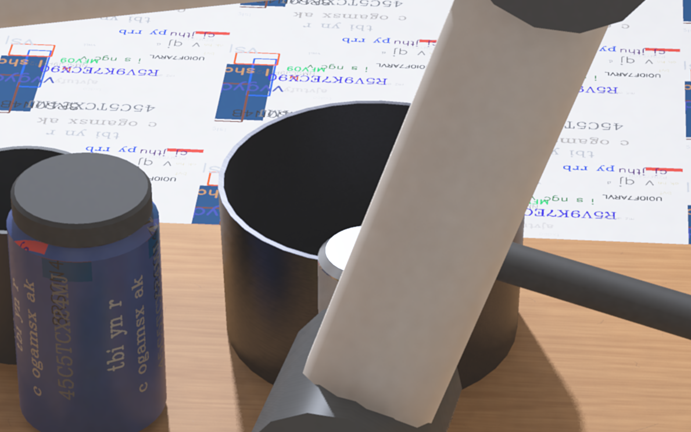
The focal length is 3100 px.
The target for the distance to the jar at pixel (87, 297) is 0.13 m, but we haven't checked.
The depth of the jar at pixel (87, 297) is 1.6 m.
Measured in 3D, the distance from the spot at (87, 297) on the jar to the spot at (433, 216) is 0.37 m.
